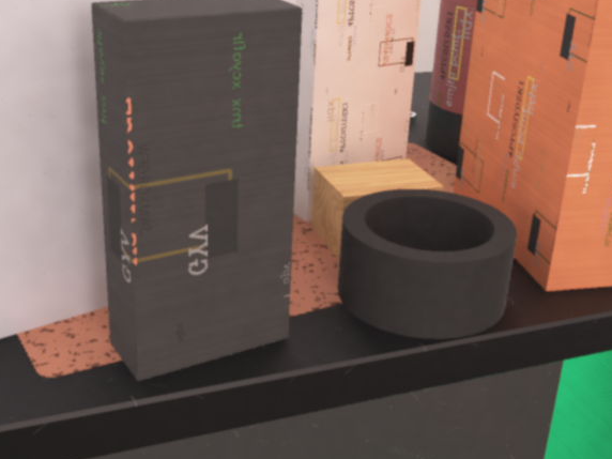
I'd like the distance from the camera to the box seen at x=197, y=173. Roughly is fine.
Roughly 42cm from the viewpoint.
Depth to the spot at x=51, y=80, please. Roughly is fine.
Maybe 44cm.
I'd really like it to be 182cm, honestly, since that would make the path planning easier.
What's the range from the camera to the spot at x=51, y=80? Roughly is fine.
Roughly 44cm from the viewpoint.
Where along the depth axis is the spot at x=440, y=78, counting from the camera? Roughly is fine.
The spot at x=440, y=78 sits about 75cm away.
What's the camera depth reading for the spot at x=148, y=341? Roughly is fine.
44cm from the camera.
